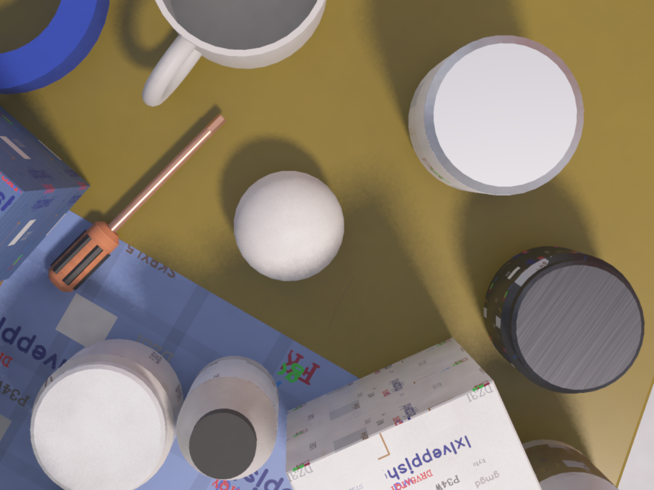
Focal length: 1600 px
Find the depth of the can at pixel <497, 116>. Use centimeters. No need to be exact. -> about 74 centimetres
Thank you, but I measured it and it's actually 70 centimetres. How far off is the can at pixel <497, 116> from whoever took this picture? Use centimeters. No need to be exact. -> 70 centimetres
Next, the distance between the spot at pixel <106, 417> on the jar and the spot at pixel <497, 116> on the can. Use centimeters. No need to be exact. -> about 22 centimetres
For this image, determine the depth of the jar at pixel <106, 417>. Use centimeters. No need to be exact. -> about 72 centimetres
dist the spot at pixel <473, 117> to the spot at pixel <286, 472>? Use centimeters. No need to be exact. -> about 18 centimetres
